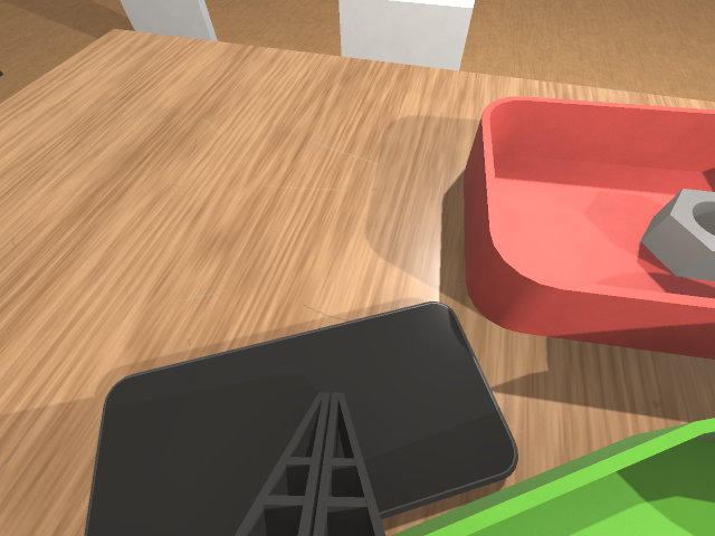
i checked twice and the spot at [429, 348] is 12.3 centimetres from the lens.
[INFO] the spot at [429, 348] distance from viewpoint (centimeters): 12.3
